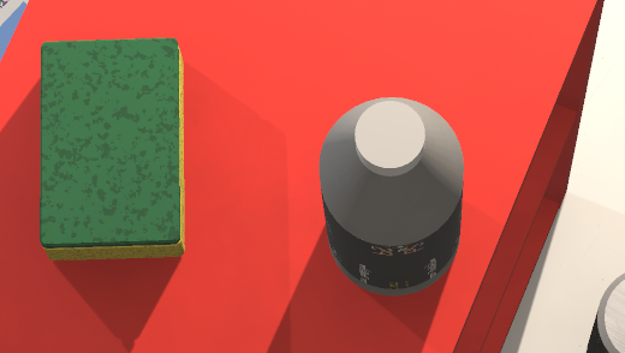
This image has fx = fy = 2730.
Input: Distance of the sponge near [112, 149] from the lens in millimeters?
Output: approx. 1311 millimetres
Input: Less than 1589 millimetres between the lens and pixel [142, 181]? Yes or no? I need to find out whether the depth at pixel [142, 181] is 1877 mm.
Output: yes
